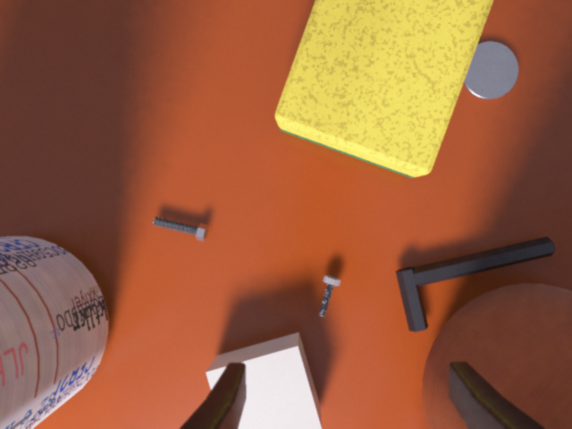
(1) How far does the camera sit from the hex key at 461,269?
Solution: Close to 7.6 inches.
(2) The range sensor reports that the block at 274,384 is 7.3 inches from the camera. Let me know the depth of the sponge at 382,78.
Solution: It's 6.9 inches away.
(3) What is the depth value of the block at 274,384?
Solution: You said it's 7.3 inches.
